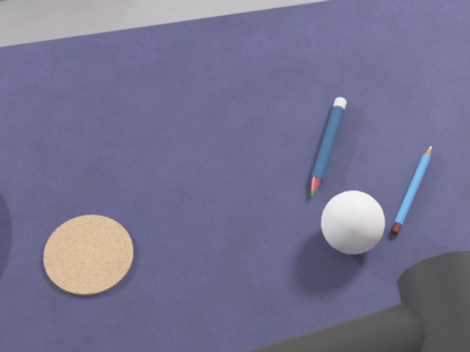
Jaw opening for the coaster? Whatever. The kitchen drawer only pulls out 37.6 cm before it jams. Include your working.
Distance from the camera ≈ 105.1 cm
Opposite edges: (43, 255), (133, 255)
Apparent size = 133 − 43 = 90 px
Focal length ≈ 1000 px
True size = distance from the camera × apparent size / focal length = 105.1 × 90 / 1000 = 9.5 cm
